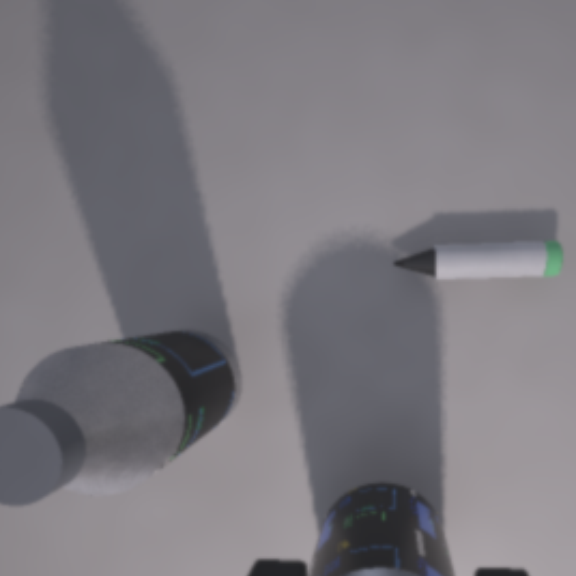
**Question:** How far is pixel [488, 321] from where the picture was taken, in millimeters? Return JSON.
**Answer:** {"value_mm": 289}

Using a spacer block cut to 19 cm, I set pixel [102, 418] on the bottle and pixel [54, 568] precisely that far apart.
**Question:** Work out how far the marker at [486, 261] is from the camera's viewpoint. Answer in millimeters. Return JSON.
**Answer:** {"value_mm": 256}

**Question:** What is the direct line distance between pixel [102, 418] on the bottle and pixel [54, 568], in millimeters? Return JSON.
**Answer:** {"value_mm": 190}

